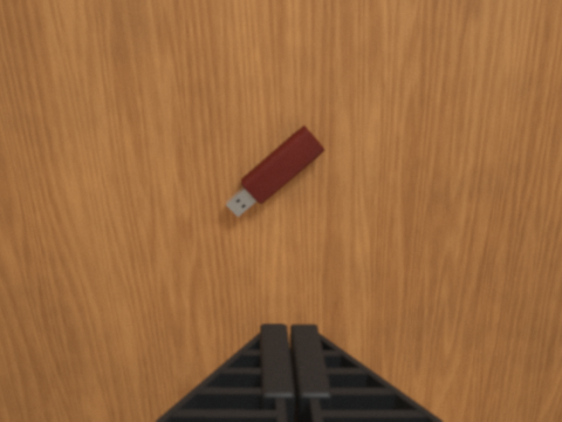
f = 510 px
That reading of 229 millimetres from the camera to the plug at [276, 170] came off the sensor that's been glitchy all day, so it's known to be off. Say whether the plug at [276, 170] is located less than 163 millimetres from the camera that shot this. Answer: No
